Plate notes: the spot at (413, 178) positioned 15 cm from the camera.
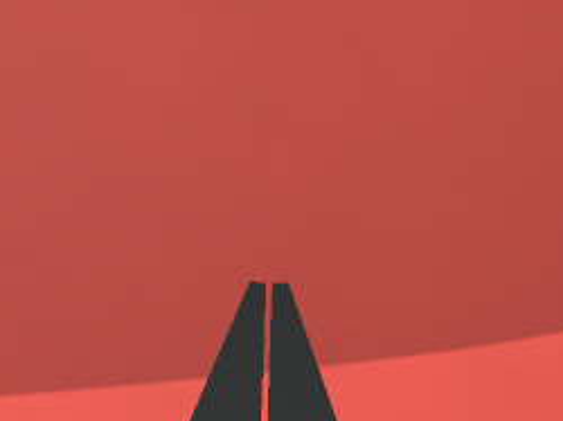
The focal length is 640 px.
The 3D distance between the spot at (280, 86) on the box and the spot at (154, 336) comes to 8.7 cm.
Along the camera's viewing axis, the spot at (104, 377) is 19.6 cm out.
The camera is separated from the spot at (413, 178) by 15 cm.
